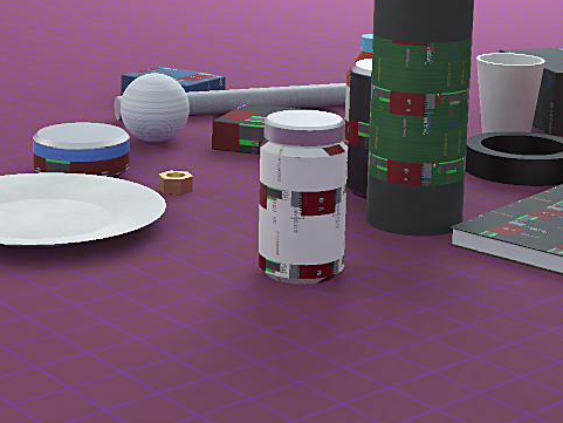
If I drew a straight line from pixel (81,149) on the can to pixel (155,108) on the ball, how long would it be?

13.4 centimeters

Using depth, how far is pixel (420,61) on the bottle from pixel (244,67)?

70.5 centimeters

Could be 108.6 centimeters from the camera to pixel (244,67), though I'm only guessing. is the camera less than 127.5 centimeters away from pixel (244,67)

No

